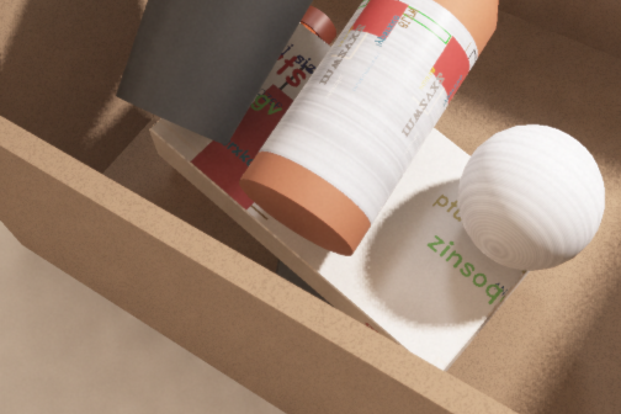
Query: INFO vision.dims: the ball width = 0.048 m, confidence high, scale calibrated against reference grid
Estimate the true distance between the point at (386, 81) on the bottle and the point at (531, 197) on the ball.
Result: The straight-line distance between the point at (386, 81) on the bottle and the point at (531, 197) on the ball is 0.061 m.
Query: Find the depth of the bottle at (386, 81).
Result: Along the camera's viewing axis, the bottle at (386, 81) is 0.323 m out.
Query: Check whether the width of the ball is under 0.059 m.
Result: Yes.
